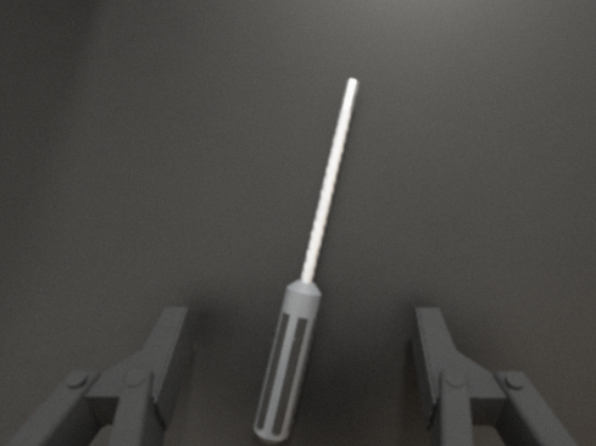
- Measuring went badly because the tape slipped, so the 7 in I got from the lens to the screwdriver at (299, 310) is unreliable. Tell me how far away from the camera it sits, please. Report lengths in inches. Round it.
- 5 in
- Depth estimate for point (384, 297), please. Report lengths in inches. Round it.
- 6 in
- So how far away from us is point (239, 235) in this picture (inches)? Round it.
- 6 in
